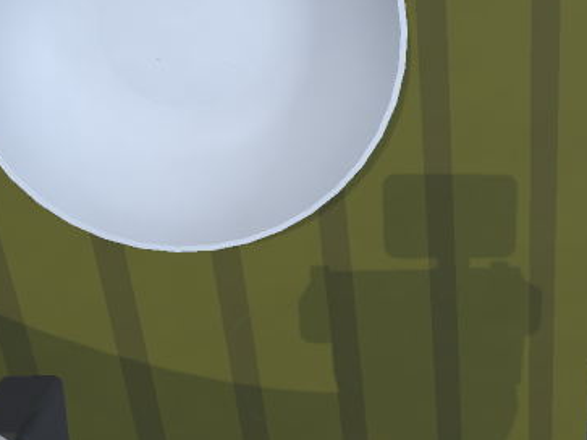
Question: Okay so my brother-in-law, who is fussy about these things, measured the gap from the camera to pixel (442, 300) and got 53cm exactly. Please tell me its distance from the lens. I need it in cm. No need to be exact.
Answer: 53cm

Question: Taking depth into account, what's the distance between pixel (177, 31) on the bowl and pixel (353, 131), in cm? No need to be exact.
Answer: ~10cm

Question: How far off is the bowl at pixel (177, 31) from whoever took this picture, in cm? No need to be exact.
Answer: ~44cm

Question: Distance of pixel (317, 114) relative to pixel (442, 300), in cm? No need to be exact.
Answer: ~15cm

